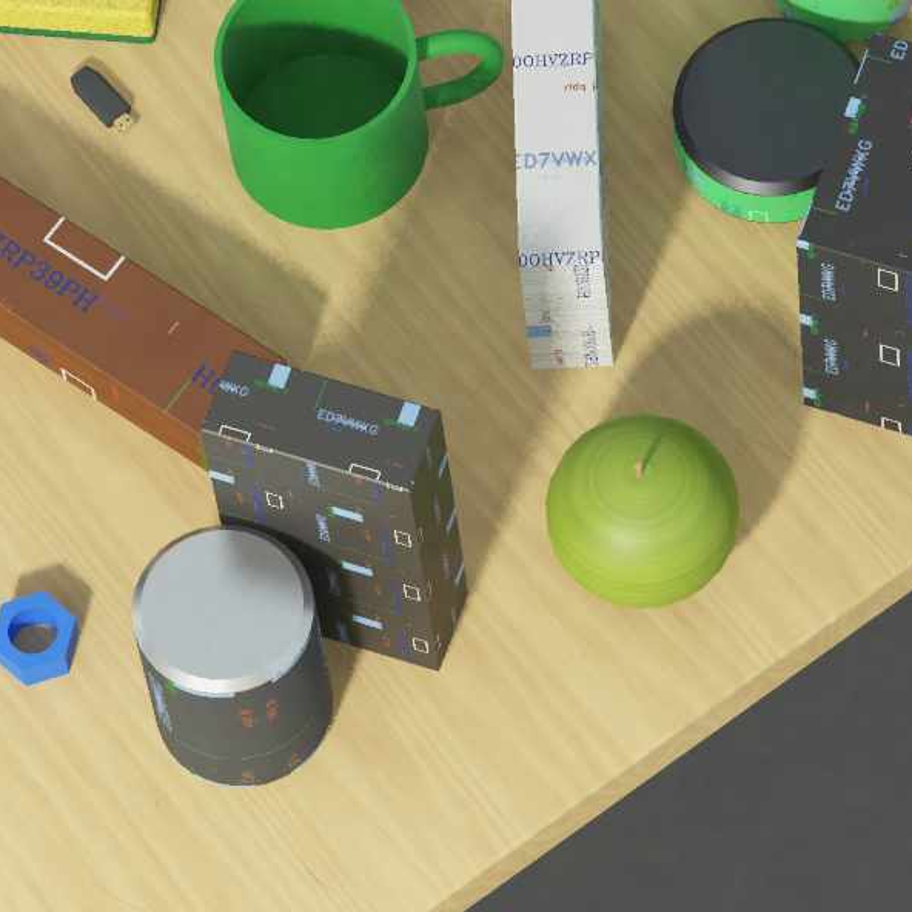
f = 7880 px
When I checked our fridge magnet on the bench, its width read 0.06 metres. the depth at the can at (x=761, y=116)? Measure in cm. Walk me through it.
Real span ≈ 7.0 cm
Edge pixels: (677, 85), (830, 141)
Apparent span = √((830 − 677)² + (141 − 85)²) = 163 px
Distance from the camera = focal length × real span ÷ apparent span = 7880 × 7.0 ÷ 163 = 338.4 cm
